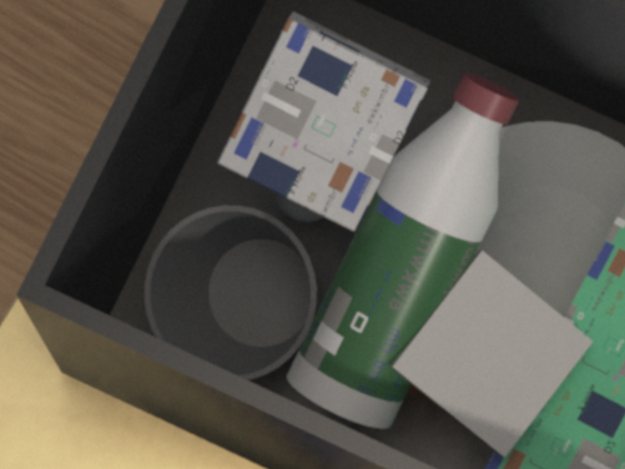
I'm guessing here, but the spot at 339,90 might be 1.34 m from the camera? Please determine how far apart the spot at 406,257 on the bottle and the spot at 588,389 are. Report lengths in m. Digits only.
0.12
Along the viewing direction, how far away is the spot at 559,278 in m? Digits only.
1.98
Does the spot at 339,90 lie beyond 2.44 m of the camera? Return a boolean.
False
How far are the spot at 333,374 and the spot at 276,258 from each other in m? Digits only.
0.15
